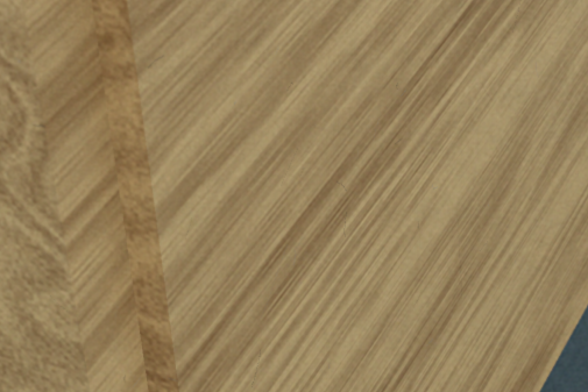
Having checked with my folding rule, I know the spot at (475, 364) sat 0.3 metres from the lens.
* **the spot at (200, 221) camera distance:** 0.195 metres
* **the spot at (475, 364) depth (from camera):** 0.3 metres
